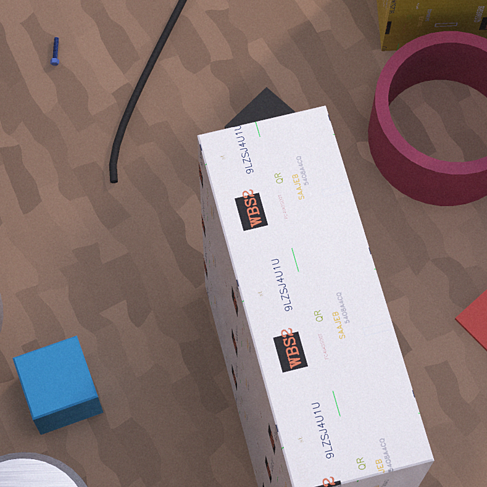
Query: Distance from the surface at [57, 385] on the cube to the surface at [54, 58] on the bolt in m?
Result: Around 0.218 m.
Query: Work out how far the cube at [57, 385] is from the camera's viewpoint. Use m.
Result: It's about 0.801 m away.
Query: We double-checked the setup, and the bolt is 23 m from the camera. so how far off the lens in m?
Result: 23 m can't be right. It looks like about 0.905 m.
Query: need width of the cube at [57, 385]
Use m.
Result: Just about 0.036 m.
